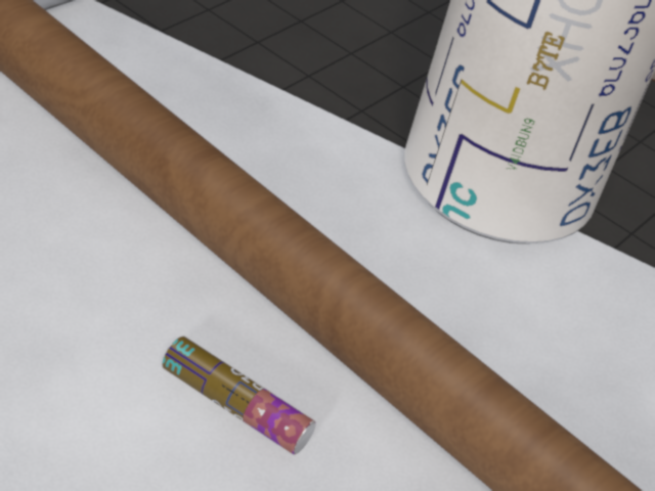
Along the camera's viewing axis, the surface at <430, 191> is 45.2cm out.
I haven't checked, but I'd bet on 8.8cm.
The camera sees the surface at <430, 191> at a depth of 45.2cm.
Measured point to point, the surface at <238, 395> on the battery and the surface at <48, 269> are 7.3cm apart.
